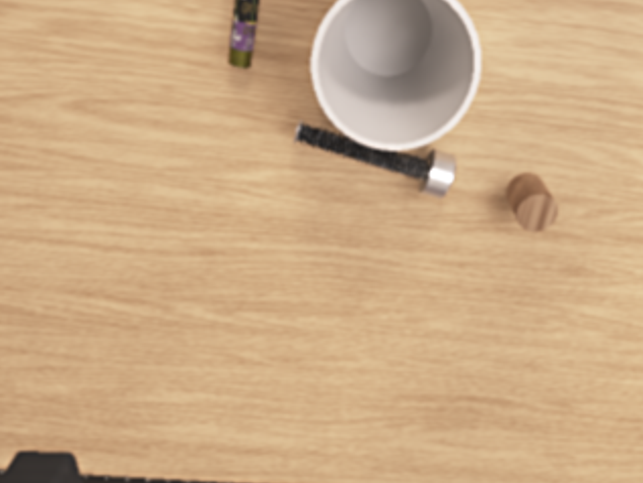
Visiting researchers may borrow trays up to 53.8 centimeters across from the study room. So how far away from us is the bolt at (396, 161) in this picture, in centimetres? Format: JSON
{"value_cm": 44.7}

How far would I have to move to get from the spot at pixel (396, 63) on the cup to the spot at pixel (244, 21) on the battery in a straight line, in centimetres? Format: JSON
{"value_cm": 9.5}

